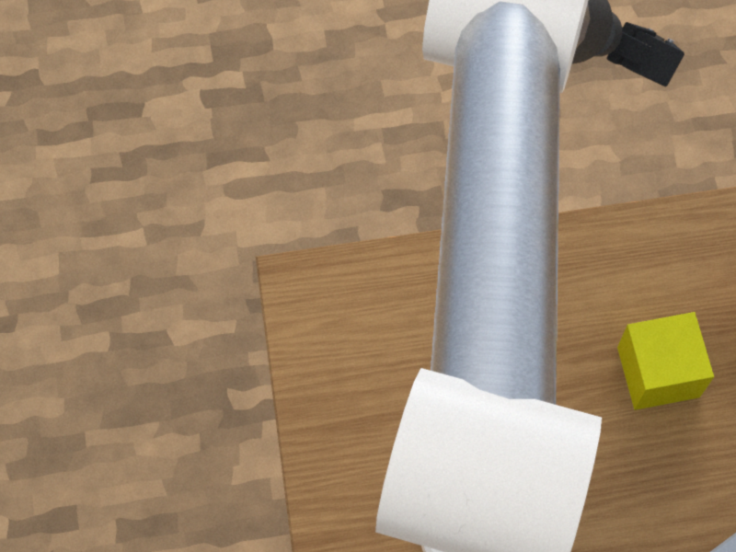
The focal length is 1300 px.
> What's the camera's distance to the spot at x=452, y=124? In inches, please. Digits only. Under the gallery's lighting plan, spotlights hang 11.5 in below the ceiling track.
24.5
